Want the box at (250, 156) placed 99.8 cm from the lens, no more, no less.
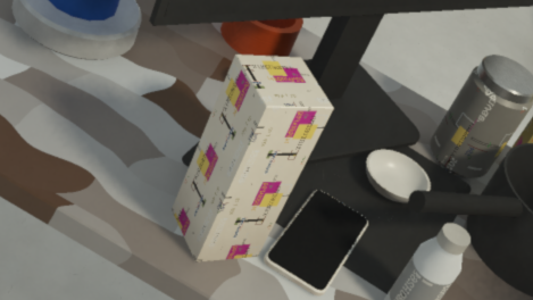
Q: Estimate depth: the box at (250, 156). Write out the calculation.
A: Physical span ≈ 21.4 cm
Edges: (210, 260), (294, 56)
Apparent span = √((294 - 210)² + (260 - 56)²) = 221 px
Focal length ≈ 970 px
Distance = focal length · physical span / apparent span = 970 · 21.4 / 221 = 93.9 cm
